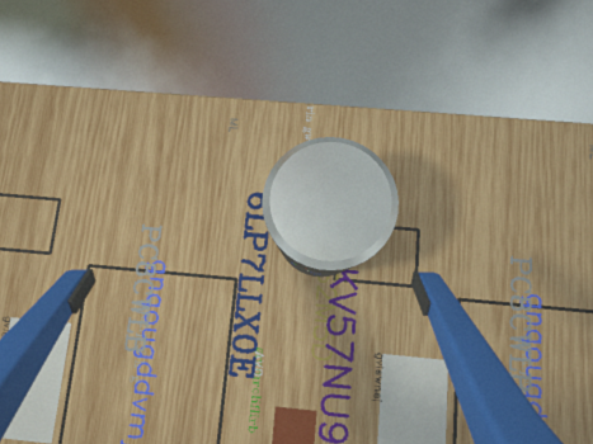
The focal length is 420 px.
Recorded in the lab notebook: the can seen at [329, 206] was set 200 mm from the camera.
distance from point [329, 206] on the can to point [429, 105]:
1003 mm
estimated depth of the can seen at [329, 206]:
200 mm
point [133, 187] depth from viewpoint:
329 mm
